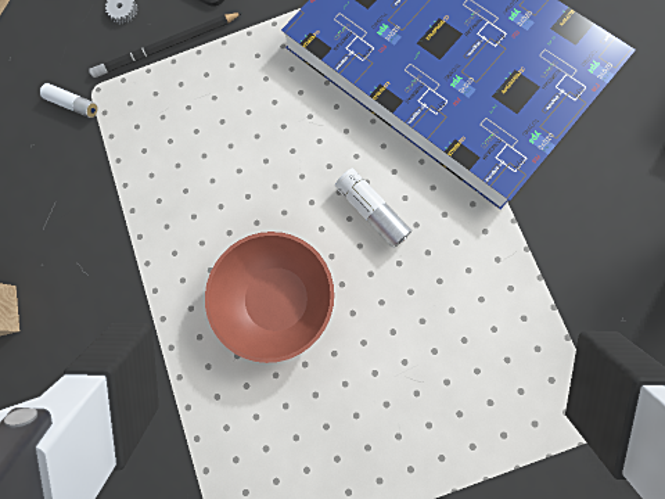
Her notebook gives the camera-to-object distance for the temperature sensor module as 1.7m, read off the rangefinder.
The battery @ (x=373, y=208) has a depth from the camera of 0.379m.
